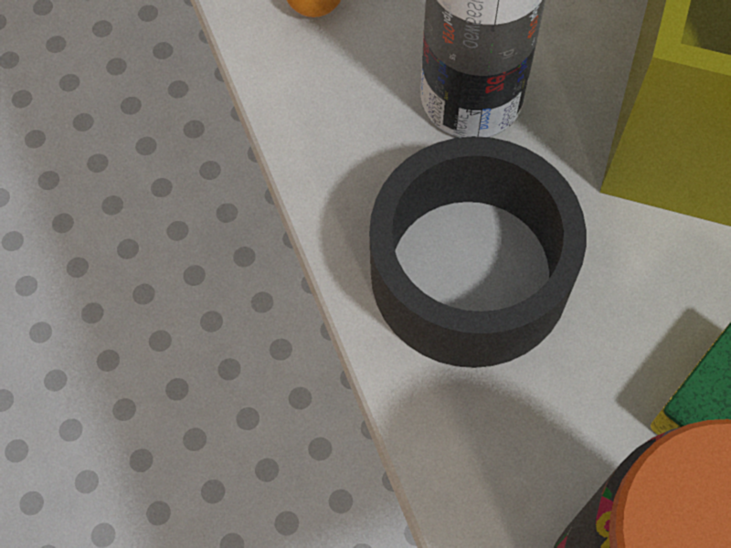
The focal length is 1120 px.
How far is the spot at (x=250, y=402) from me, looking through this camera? 1177 millimeters.
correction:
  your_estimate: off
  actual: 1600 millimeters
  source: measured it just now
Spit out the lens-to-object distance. 1600 millimeters.
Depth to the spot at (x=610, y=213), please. 752 millimeters.
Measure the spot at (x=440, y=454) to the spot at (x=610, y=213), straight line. 202 millimeters.
